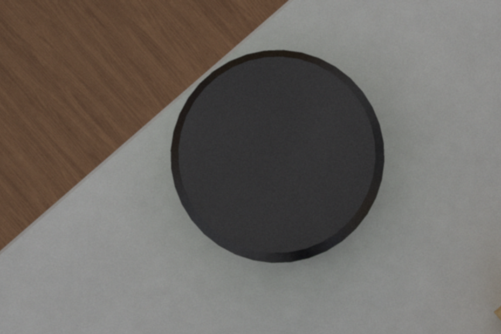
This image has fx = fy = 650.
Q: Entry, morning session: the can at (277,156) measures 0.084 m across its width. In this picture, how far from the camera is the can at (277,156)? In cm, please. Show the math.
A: Actual span ≈ 8.4 cm, as given
Endpoints: (176, 122), (378, 190)
Span in pixels = √((378 - 176)² + (190 - 122)²) = 213 px
Distance = focal length × actual span / span in pixels = 650 × 8.4 / 213 = 25.6 cm
